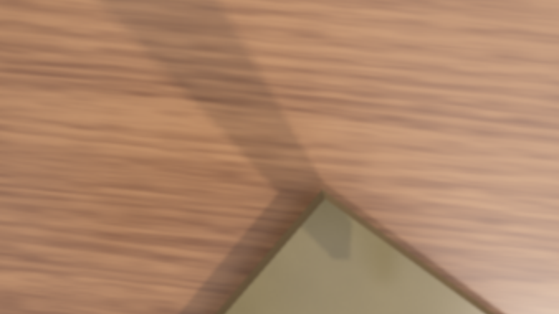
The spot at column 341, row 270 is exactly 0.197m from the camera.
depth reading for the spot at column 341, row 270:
0.197m
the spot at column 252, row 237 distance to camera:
0.203m
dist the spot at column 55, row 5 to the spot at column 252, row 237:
0.109m
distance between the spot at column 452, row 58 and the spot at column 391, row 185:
0.048m
